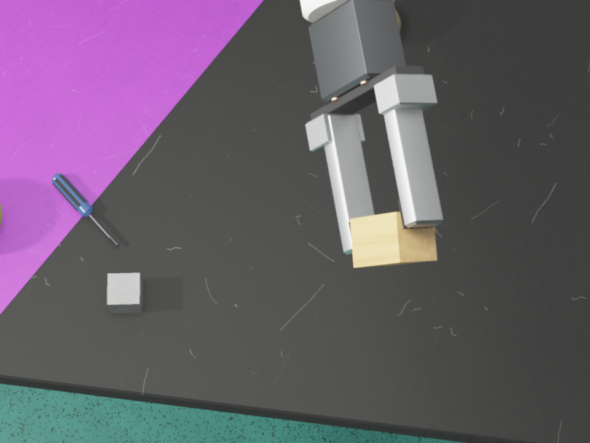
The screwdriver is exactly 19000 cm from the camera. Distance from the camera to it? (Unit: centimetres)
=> About 153.5 cm, going by the photo. Is 19000 cm a typo?
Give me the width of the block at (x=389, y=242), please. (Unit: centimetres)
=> about 3.3 cm
